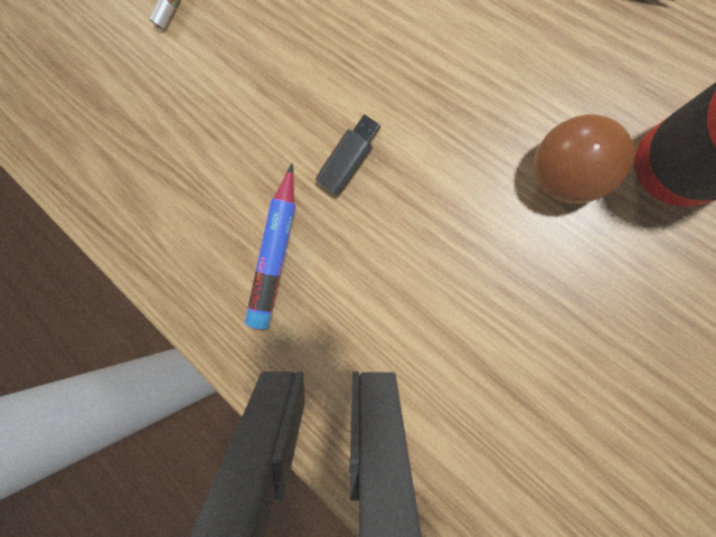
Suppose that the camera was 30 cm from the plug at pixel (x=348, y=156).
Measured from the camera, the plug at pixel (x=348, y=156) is 30 cm away.
